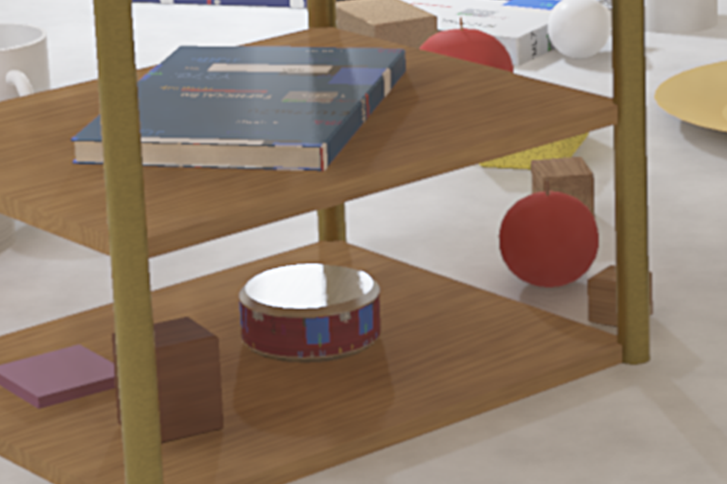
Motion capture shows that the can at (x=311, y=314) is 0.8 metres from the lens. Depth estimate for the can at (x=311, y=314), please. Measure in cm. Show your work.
Depth = 80.0 cm (from the question)
Answer: 80.0 cm
